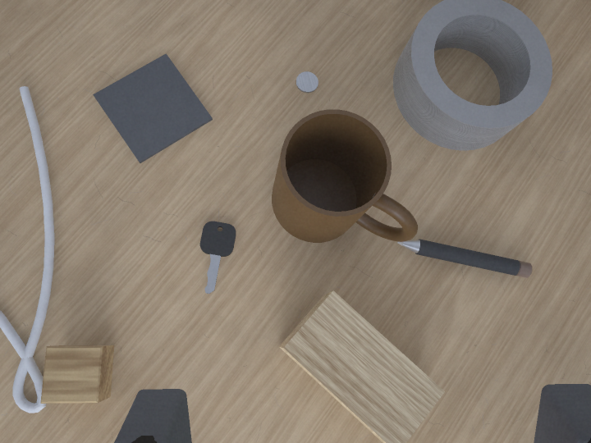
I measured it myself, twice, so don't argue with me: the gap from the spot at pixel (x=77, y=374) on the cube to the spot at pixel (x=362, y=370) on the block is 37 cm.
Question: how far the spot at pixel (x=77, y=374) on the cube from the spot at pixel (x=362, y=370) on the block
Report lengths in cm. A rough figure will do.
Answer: Straight line: 37 cm.

